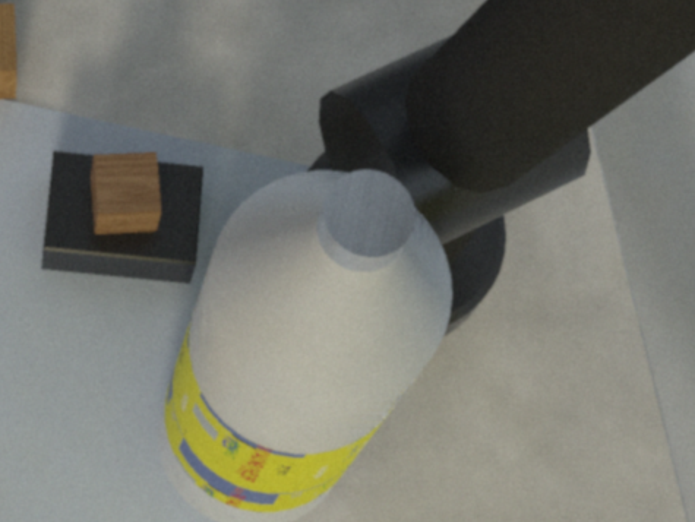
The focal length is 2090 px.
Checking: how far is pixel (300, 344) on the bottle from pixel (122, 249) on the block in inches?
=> roughly 9.9 in
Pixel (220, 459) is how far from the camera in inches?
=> Roughly 33.6 in from the viewpoint.
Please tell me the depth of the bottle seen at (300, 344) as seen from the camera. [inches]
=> 28.1 in or so.
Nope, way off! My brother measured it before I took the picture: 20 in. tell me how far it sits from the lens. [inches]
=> 20 in.
